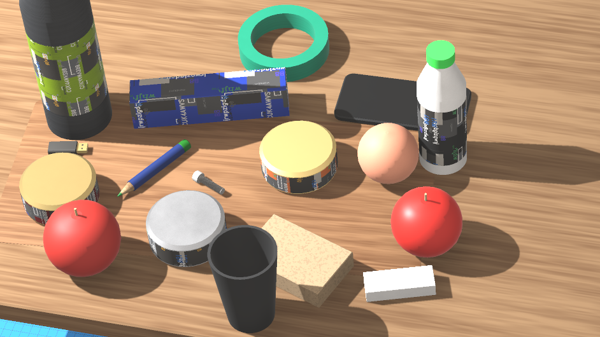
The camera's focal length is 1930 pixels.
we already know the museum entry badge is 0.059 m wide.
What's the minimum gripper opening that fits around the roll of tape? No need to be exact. 0.1 m
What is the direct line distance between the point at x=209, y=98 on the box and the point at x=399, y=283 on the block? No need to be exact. 0.3 m
